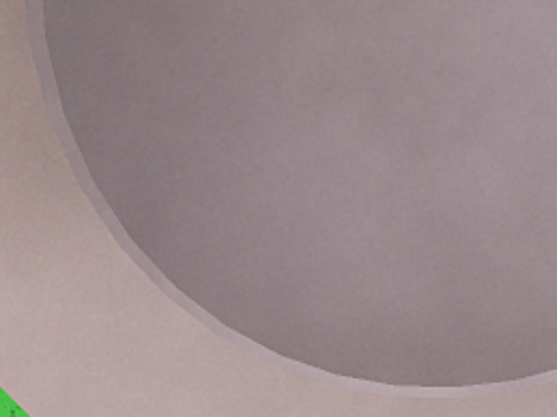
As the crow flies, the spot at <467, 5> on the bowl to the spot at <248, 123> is 5.7 cm.
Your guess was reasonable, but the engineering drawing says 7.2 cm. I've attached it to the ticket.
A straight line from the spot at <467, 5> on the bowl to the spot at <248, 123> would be 7.2 cm long.
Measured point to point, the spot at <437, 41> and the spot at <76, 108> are 10.2 cm apart.
